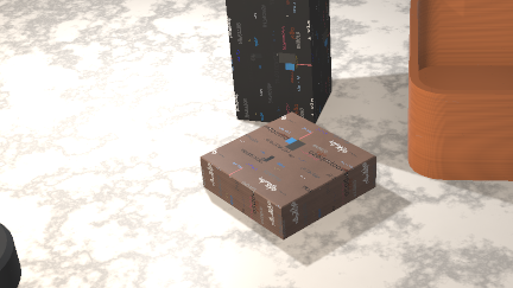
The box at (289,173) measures 10.8 centimeters across.
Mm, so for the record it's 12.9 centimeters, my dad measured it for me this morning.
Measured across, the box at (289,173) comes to 12.9 centimeters.
